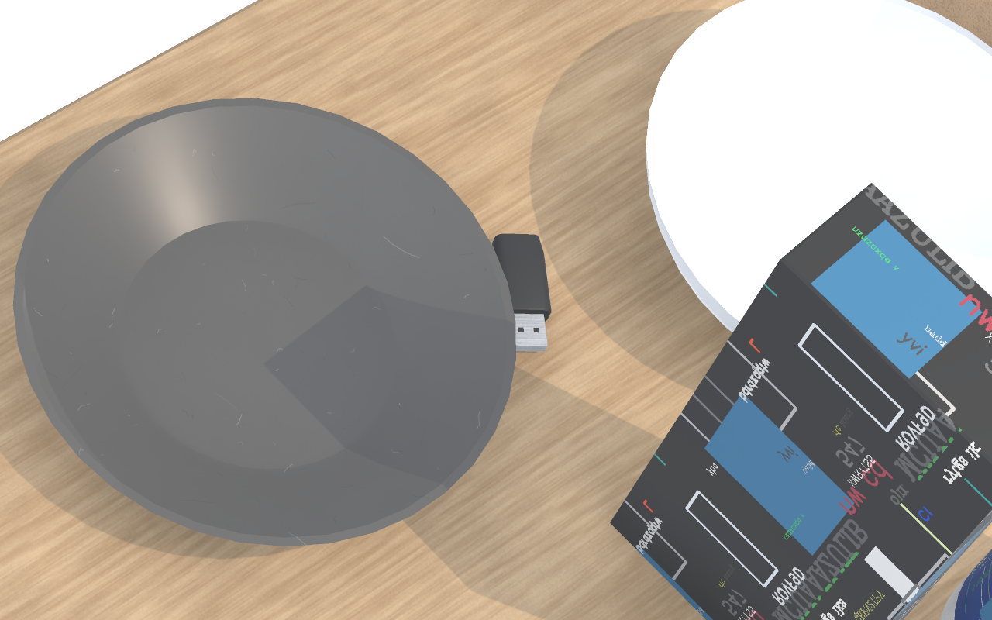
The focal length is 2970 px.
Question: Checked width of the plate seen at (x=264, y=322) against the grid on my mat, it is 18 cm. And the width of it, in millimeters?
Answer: 180 millimetres

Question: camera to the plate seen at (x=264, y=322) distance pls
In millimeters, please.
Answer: 1078 millimetres from the camera.

